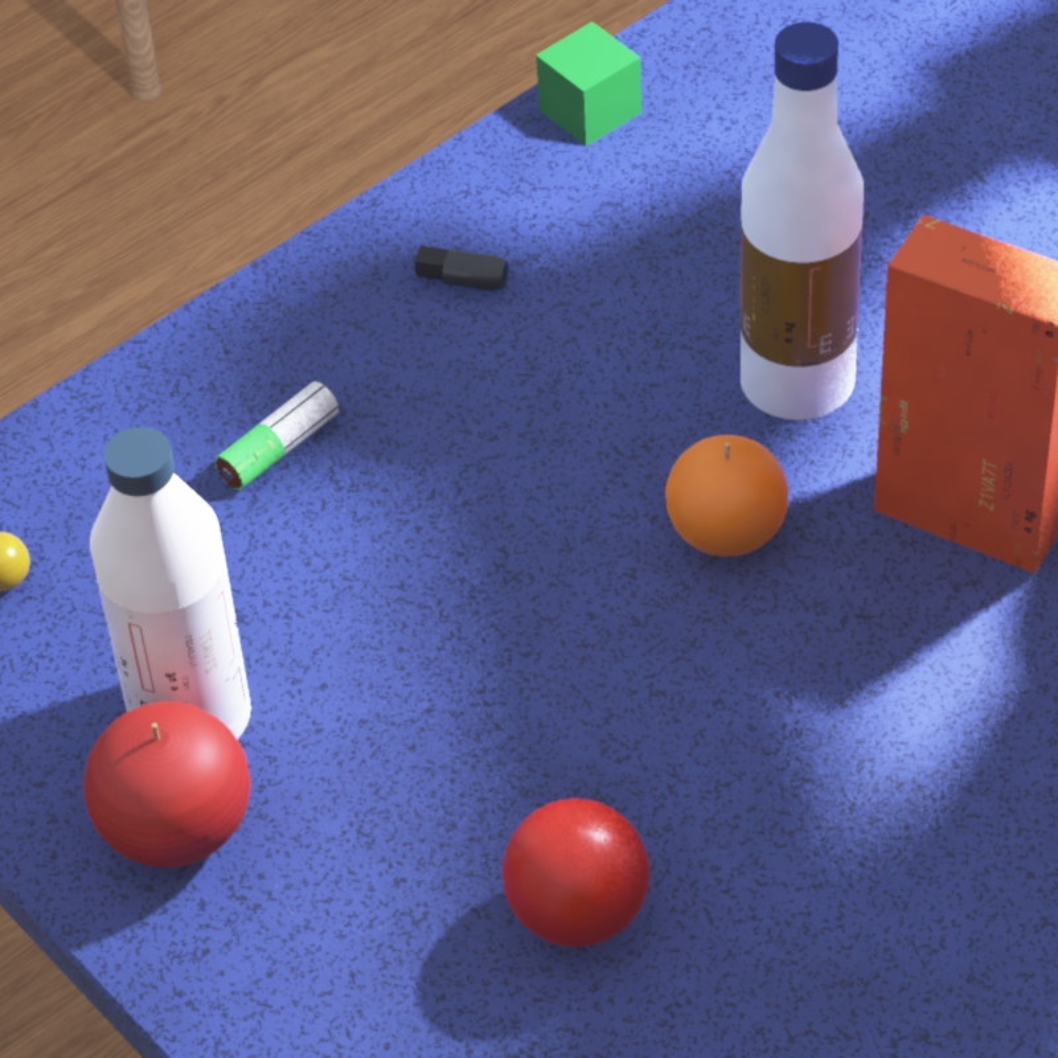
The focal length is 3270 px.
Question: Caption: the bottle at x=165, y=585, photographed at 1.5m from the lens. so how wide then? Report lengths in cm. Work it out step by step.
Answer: Distance from the camera ≈ 150.0 cm, as given
Endpoints: (102, 598), (227, 575)
Apparent size = √((227 - 102)² + (598 - 575)²) = 127 px
True size = distance from the camera × apparent size / focal length = 150.0 × 127 / 3270 = 5.8 cm
